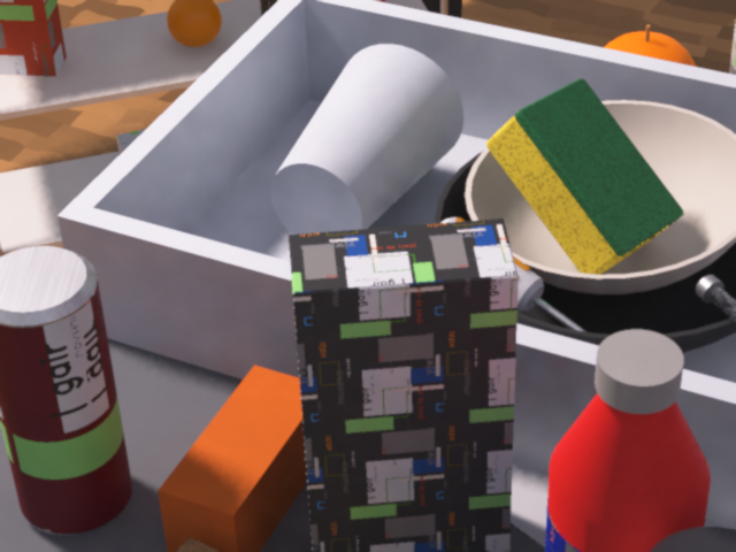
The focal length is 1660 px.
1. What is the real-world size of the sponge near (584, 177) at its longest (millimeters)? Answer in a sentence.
It's 91mm long.
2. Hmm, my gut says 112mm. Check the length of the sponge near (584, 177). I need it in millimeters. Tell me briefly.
close to 91mm
